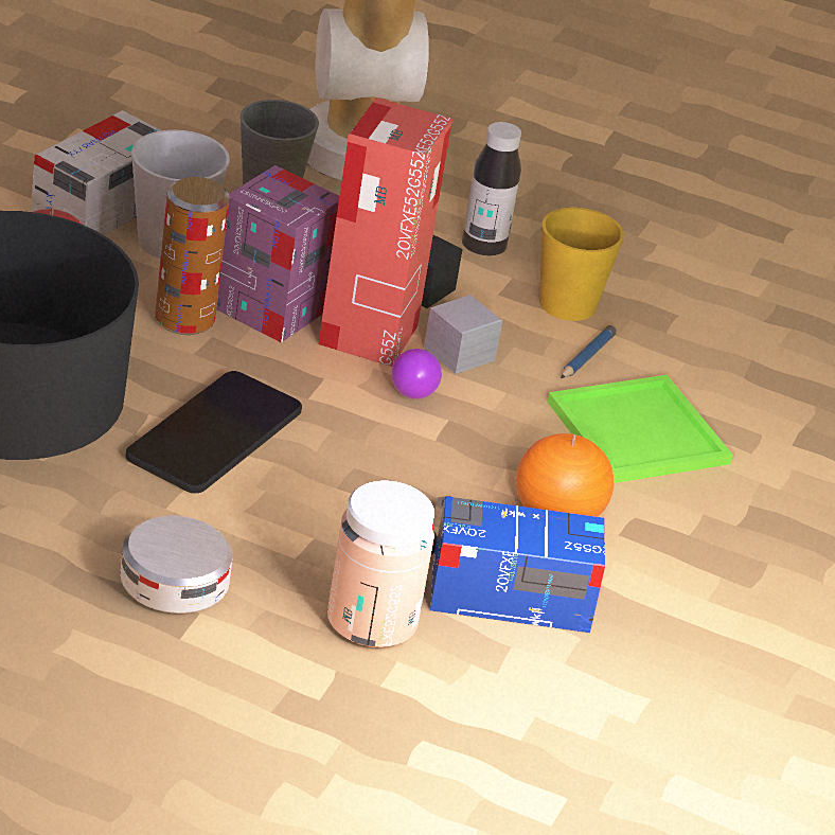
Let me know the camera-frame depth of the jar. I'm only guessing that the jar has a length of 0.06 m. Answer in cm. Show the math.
Actual size ≈ 12.6 cm
Edge pixels: (368, 645), (395, 482)
Size in pixels = √((395 - 368)² + (645 - 482)²) = 165 px
Focal length ≈ 2870 px
Depth = focal length × actual size / size in pixels = 2870 × 12.6 / 165 = 219.2 cm
